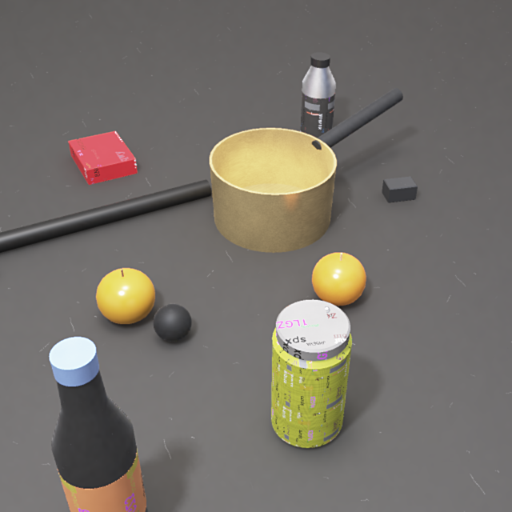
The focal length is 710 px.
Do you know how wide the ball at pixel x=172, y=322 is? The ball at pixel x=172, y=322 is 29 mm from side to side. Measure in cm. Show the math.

True size: about 2.9 cm (your figure)
Answer: 2.9 cm
